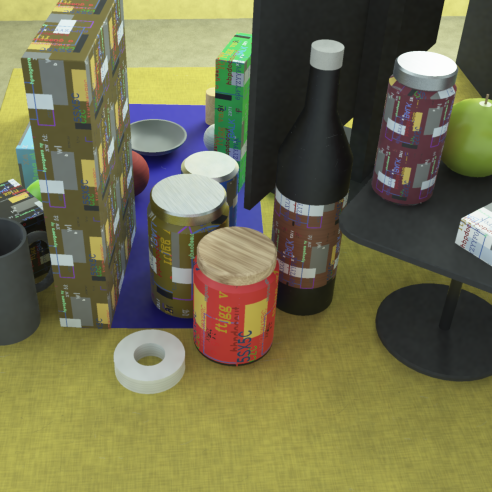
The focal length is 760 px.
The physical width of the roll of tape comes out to 2.8 inches.
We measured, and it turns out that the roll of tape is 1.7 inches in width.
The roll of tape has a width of 1.7 inches.
